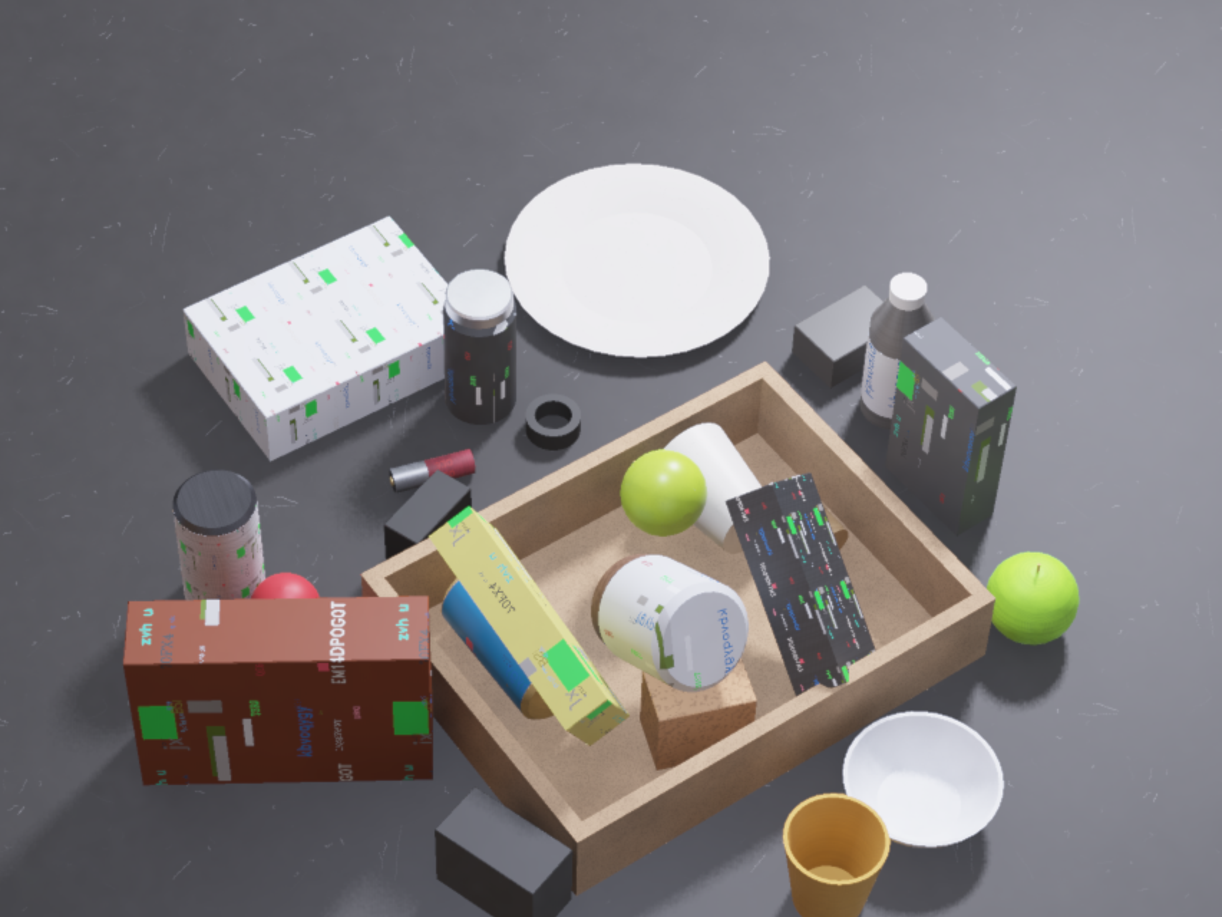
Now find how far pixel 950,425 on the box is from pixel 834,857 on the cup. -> ~0.37 metres
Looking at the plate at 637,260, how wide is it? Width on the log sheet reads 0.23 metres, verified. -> 0.23 metres
